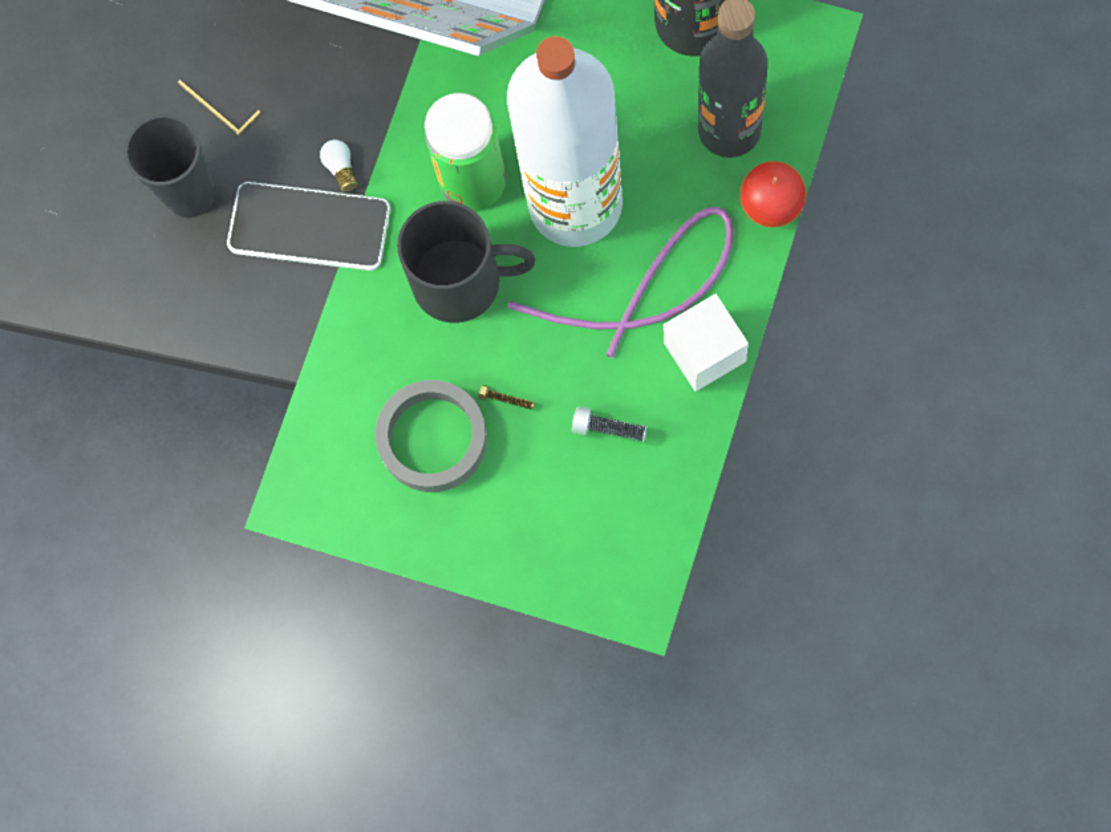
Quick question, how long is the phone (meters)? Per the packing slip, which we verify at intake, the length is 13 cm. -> 0.13m
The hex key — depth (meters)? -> 1.71m
